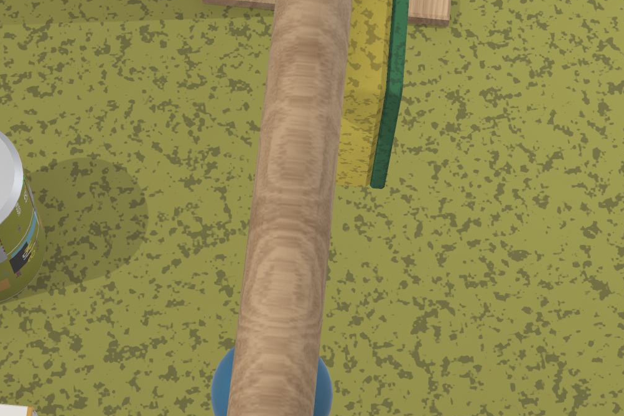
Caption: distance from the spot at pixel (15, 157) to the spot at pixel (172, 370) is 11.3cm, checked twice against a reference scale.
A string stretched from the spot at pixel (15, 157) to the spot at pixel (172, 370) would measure 11.3cm.
